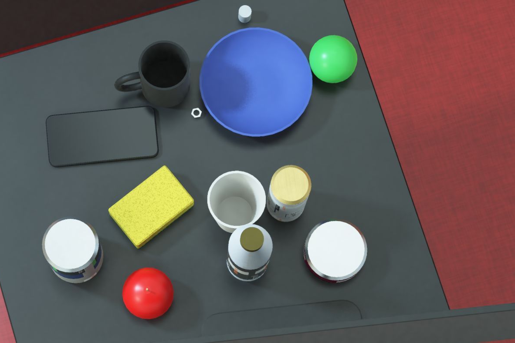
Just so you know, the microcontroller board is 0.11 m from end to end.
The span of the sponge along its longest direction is 0.1 m.
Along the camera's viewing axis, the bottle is 1.97 m out.
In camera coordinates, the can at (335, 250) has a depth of 2.1 m.
